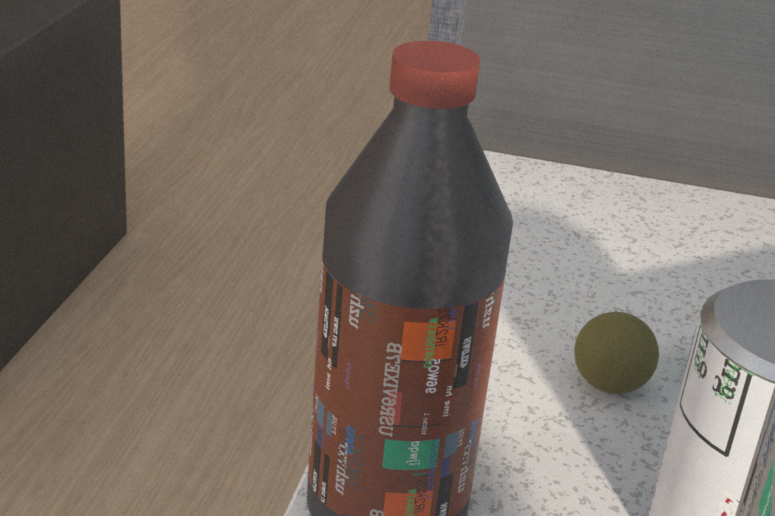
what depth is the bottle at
About 0.415 metres.
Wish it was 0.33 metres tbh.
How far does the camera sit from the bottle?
About 0.415 metres.
